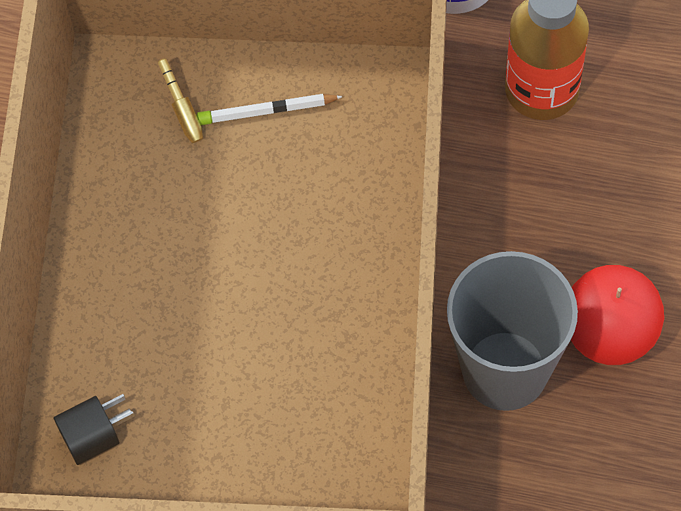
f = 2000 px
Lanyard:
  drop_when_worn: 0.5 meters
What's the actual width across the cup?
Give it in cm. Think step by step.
Depth ~ 116.1 cm
Edge pixels: (455, 345), (577, 311)
Size in pixels = sqrt((577 - 455)**2 + (345 - 311)**2) = 127 px
Actual size = depth * size in pixels / focal length = 116.1 * 127 / 2000 = 7.4 cm
